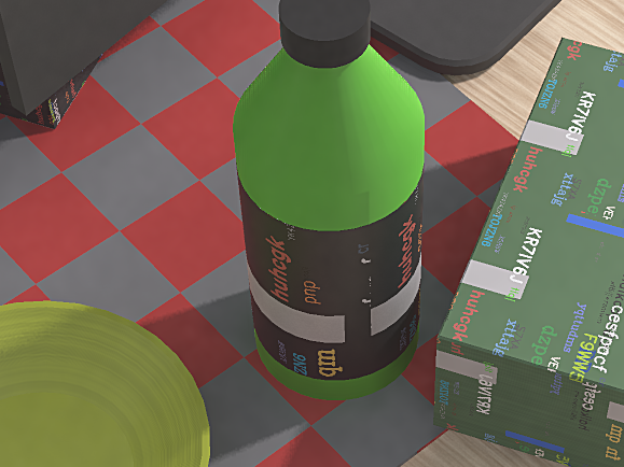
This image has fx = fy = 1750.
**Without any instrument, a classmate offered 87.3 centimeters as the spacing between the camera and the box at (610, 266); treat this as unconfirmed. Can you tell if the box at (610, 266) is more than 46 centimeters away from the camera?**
yes

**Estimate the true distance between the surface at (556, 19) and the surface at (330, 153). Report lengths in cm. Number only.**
27.4

